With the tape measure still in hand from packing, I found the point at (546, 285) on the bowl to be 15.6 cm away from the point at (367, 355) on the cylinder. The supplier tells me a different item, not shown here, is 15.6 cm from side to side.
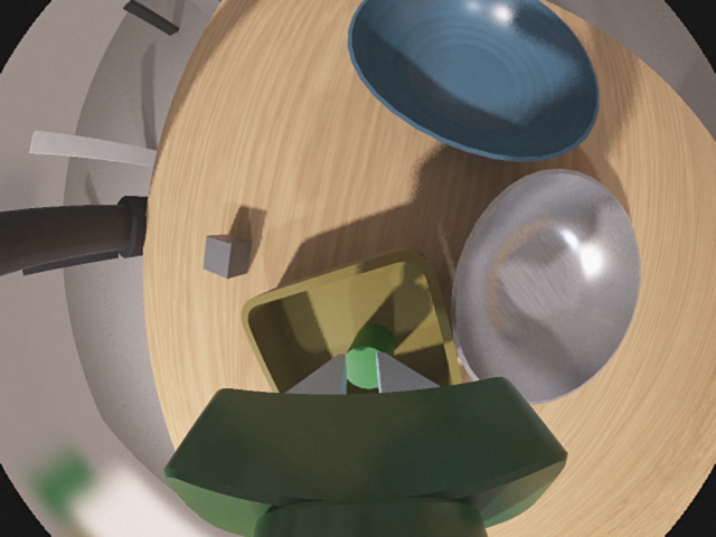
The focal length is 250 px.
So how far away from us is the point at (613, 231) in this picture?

Approx. 11.9 cm.

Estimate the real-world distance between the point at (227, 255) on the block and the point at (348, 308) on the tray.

Approx. 11.1 cm.

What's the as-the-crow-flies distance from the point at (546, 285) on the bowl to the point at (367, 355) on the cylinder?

15.6 cm.

